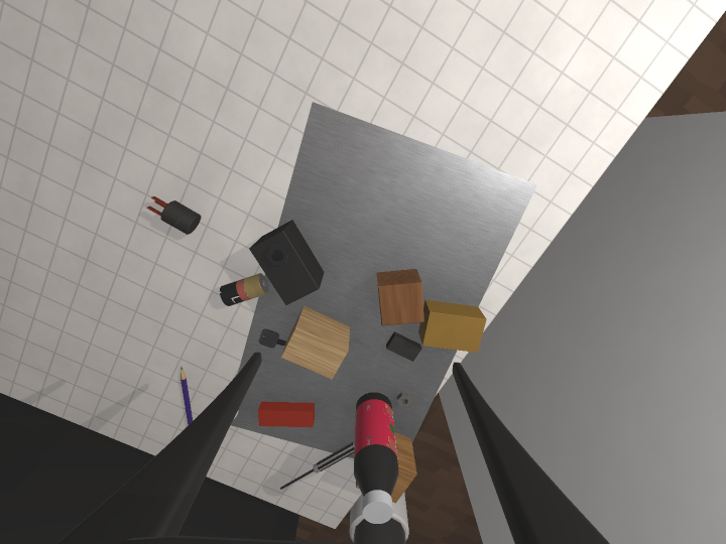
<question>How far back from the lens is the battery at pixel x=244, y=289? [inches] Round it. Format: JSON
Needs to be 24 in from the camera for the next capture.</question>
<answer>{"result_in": 17}</answer>
